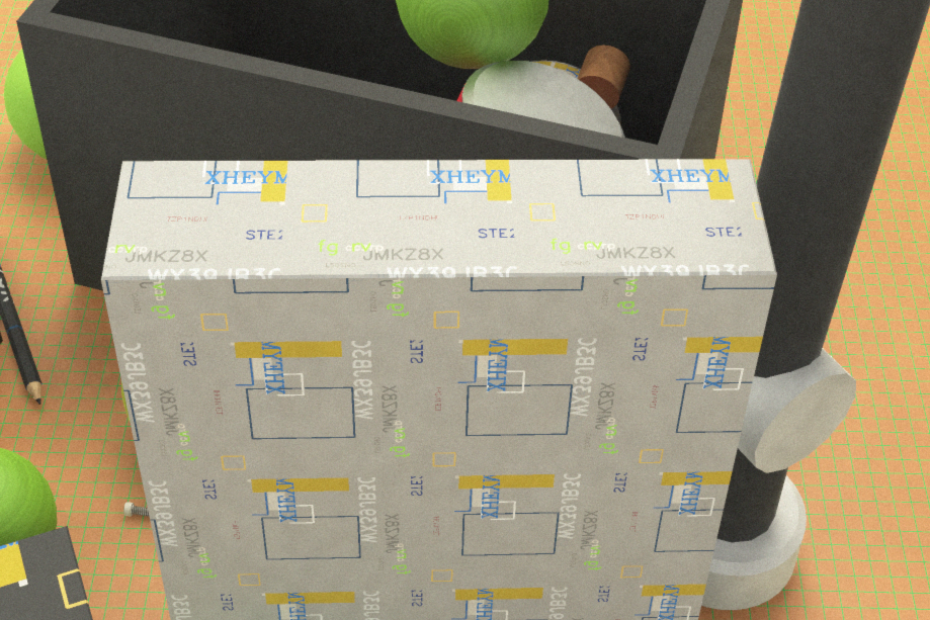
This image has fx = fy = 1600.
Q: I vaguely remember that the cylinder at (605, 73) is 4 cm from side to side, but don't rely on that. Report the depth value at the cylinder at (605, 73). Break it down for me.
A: True size ≈ 2.4 cm
Endpoints: (582, 66), (624, 82)
Apparent size = √((624 − 582)² + (82 − 66)²) = 45 px
Distance from the camera = focal length × true size ÷ apparent size = 1600 × 2.4 ÷ 45 = 85.3 cm
